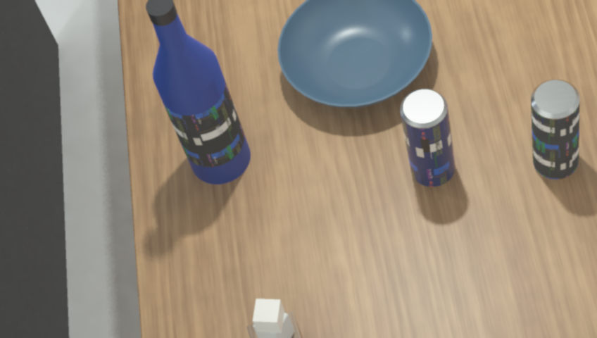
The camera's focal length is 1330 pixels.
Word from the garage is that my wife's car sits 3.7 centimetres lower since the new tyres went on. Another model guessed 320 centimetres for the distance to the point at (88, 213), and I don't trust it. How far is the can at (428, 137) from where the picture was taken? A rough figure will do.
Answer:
148 centimetres
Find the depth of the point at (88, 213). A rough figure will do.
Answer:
238 centimetres
